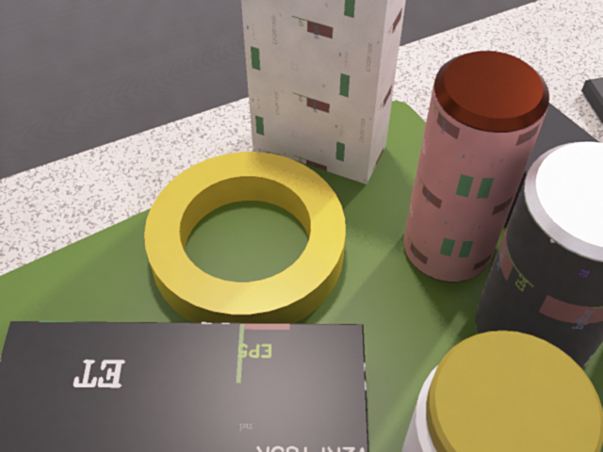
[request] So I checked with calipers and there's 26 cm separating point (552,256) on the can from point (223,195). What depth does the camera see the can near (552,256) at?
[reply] 38 cm
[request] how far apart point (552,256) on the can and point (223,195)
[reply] 26 cm
